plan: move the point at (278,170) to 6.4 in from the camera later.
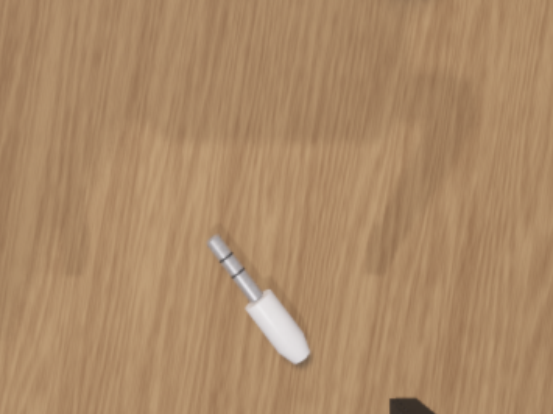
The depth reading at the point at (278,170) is 7.8 in.
